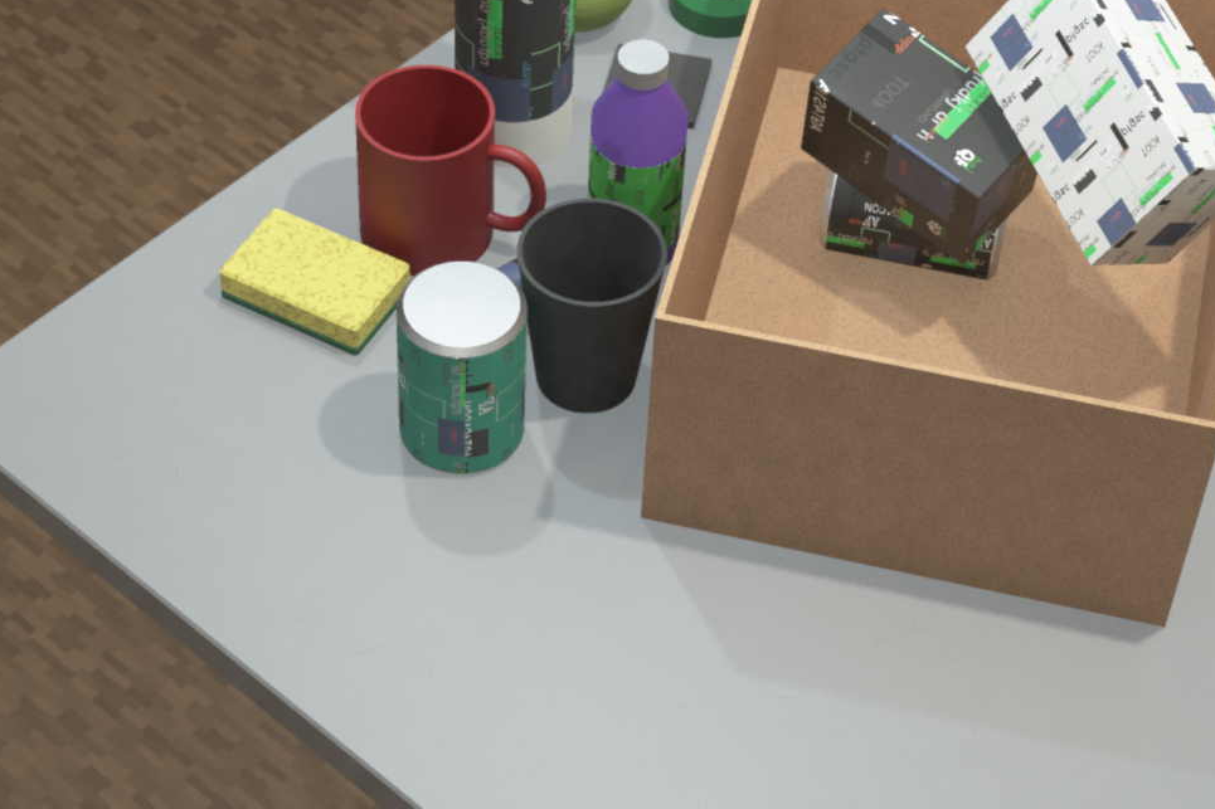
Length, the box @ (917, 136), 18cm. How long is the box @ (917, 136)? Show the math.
Real span ≈ 18.0 cm, as given
There's nothing to calculate: the length is 18.0 cm.
